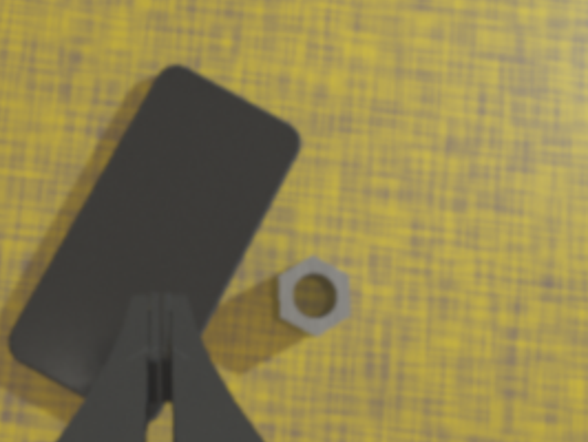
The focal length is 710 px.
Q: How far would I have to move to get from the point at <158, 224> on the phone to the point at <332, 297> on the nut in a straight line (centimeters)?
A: Around 8.7 centimeters
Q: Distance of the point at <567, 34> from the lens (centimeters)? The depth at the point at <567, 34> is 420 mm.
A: 42 centimeters
